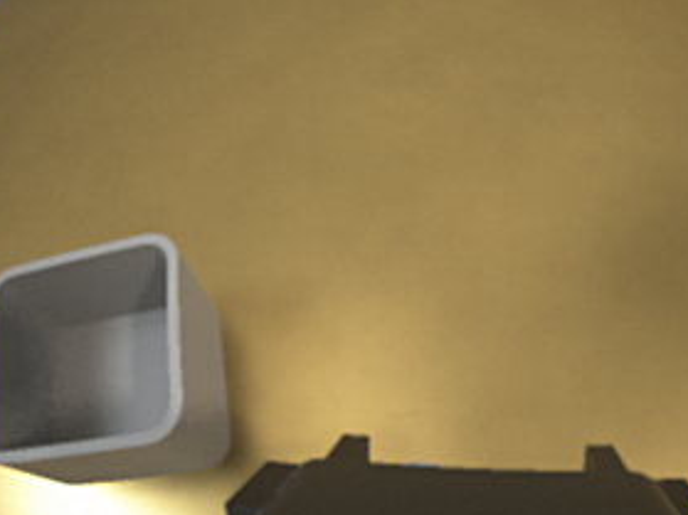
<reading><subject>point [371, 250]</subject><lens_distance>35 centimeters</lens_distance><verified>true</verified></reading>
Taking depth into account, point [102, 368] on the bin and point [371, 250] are 19 centimeters apart.
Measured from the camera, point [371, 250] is 35 centimeters away.
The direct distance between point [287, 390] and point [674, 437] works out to 23 centimeters.
